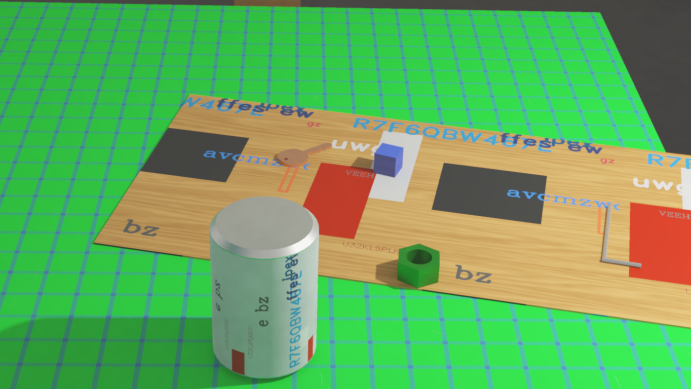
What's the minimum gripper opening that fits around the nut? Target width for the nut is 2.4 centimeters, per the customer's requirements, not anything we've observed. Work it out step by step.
Distance from the camera ≈ 99.3 cm
Edge pixels: (397, 264), (439, 267)
Size in the image = √((439 - 397)² + (267 - 264)²) = 42 px
Focal length ≈ 1290 px
Actual size = distance from the camera · size in the image / focal length = 99.3 · 42 / 1290 = 3.2 cm
